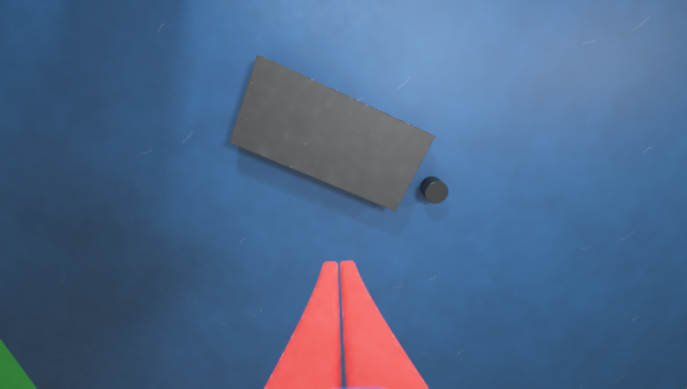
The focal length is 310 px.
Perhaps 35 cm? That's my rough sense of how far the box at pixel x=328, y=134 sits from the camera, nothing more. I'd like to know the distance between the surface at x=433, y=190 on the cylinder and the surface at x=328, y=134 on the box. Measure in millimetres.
157 mm.
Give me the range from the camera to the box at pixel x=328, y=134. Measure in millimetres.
378 mm.
